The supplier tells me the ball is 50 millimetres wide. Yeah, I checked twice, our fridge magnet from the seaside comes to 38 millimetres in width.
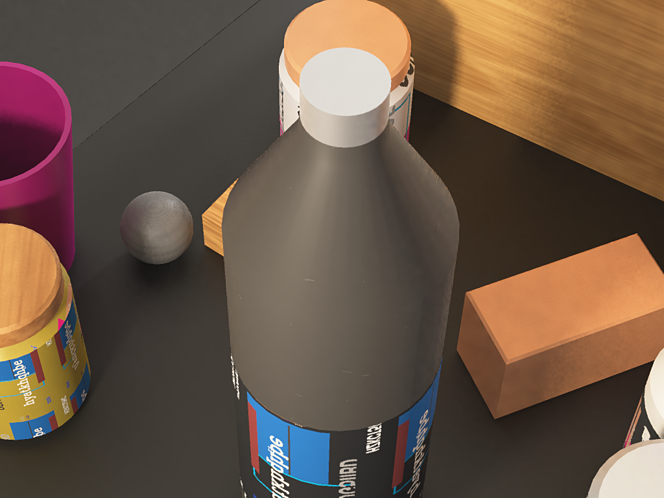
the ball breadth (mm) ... 50
